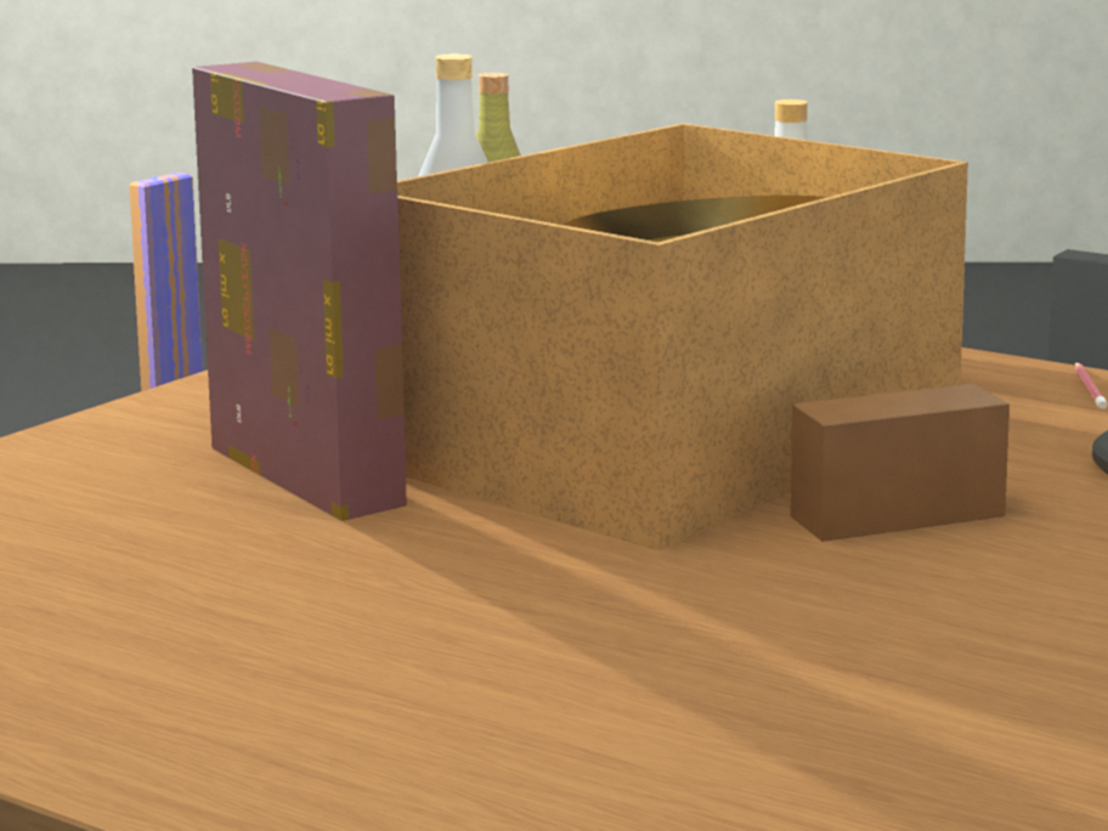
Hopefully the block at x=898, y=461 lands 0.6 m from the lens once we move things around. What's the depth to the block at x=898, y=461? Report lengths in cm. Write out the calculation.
Real size: about 16.0 cm
Edges: (791, 474), (1007, 450)
Size in the image = sqrt((1007 - 791)^2 + (474 - 450)^2) = 217 px
Focal length: about 2140 px
Distance = focal length * real size / size in the image = 2140 * 16.0 / 217 = 157.8 cm
